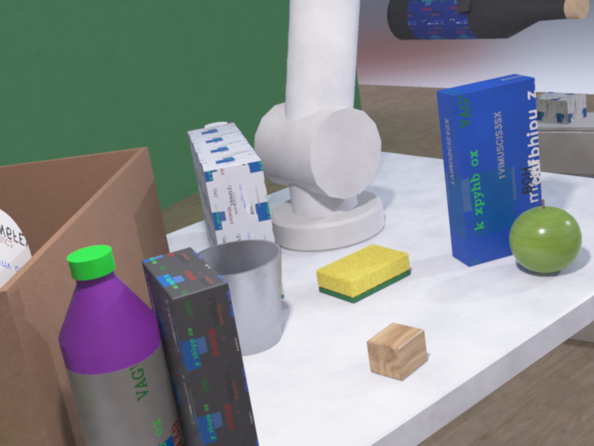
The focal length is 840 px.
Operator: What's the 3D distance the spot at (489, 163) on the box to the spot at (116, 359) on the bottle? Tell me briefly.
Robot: I'd say 475mm.
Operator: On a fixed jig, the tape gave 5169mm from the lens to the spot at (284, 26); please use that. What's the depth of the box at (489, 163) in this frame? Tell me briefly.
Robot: The depth is 870mm.
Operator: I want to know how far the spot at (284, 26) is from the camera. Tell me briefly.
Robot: I'll go with the given 5169mm.
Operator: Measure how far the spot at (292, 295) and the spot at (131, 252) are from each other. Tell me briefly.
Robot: I get 184mm.
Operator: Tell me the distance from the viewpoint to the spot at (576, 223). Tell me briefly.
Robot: That's 837mm.
